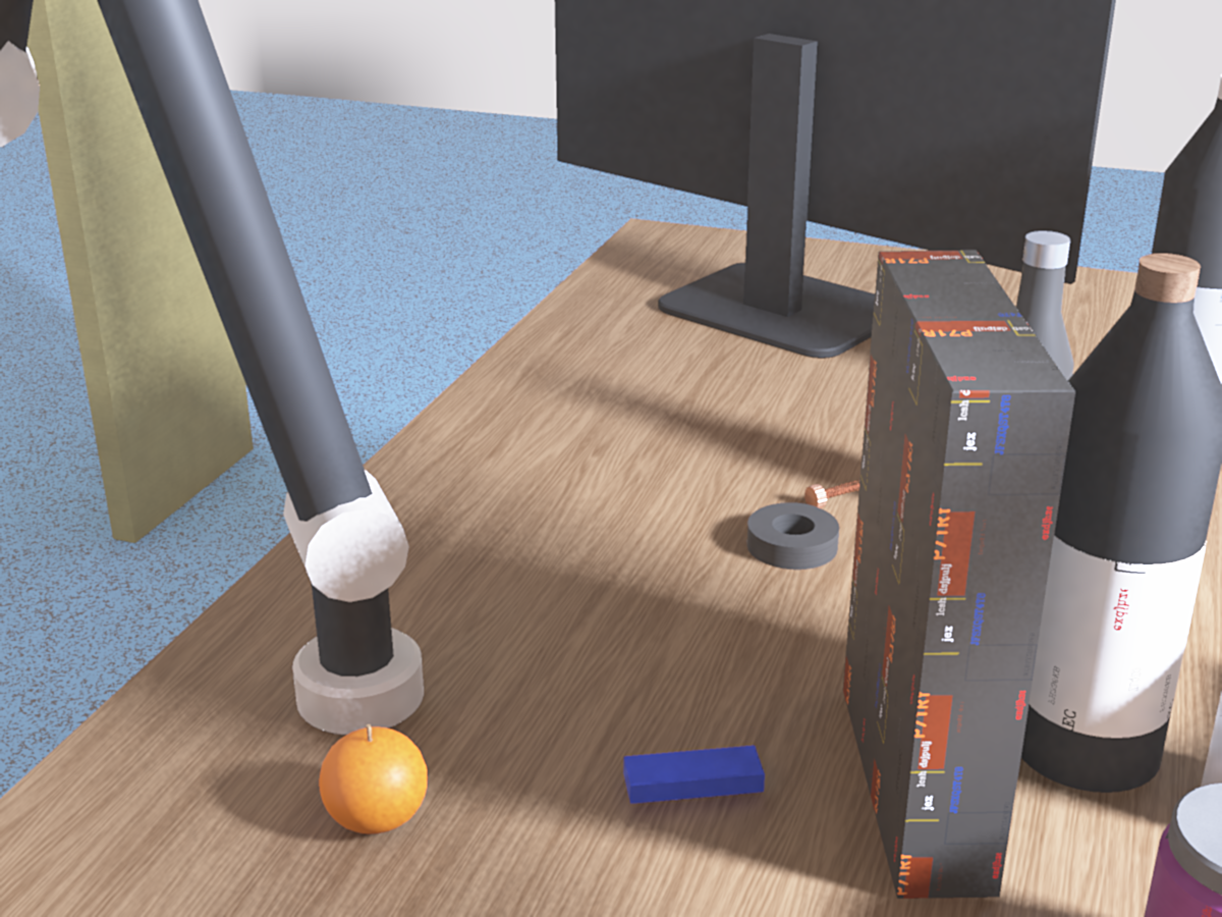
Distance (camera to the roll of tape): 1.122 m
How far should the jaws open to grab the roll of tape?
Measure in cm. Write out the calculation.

Depth = 112.2 cm, as given
Endpoints: (747, 535), (838, 535)
Span in pixels = 838 − 747 = 91 px
Focal length ≈ 1520 px
Real span = depth × span in pixels ÷ focal length = 112.2 × 91 ÷ 1520 = 6.7 cm
